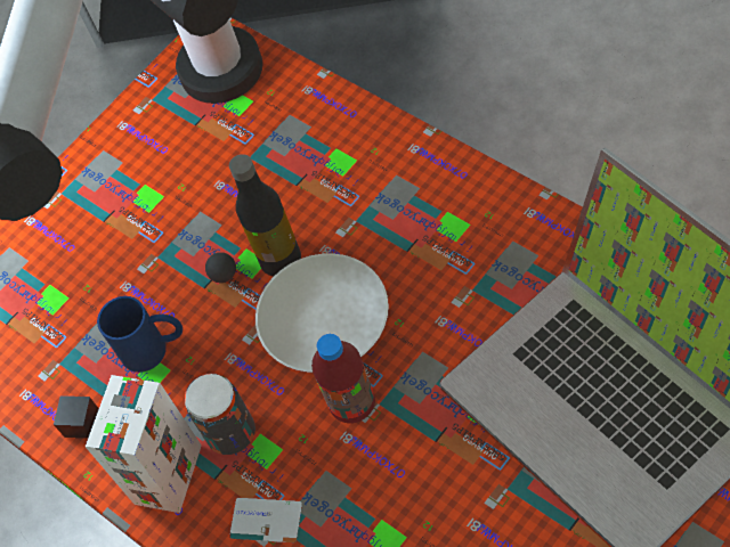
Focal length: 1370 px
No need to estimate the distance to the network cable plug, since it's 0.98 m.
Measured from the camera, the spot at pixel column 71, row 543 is 2.61 m away.
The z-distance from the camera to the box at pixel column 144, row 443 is 1.6 m.
